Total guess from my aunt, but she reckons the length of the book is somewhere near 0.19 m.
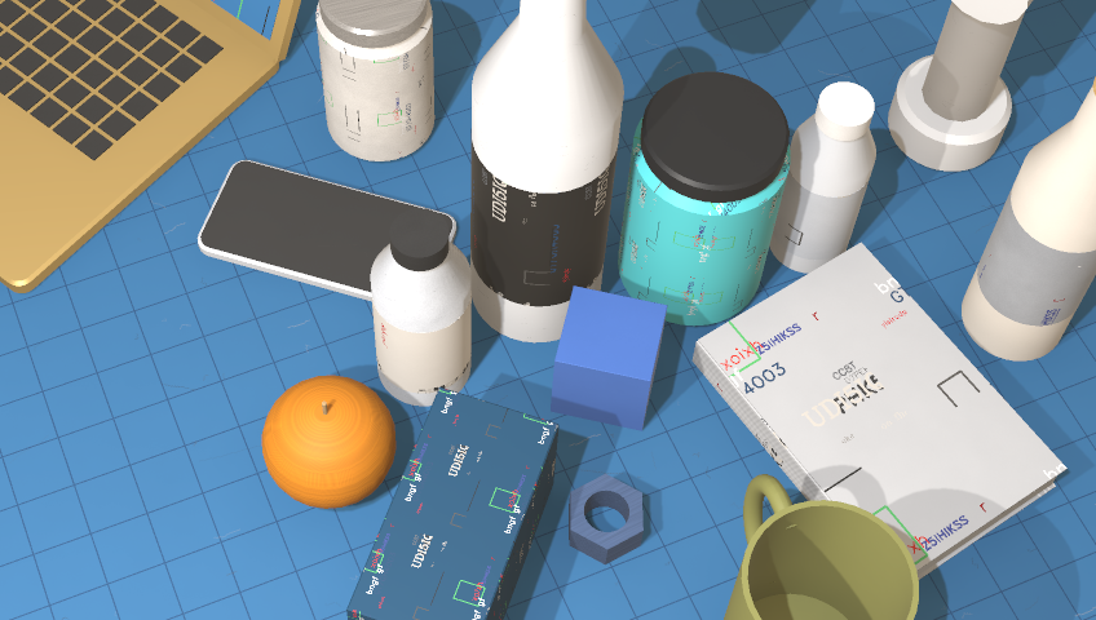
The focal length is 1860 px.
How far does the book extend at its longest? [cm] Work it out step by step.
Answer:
Distance ≈ 103.0 cm
Opposite edges: (768, 298), (983, 535)
Apparent span = sqrt((983 - 768)^2 + (535 - 298)^2) = 320 px
Physical span = distance * apparent span / focal length = 103.0 * 320 / 1860 = 17.7 cm
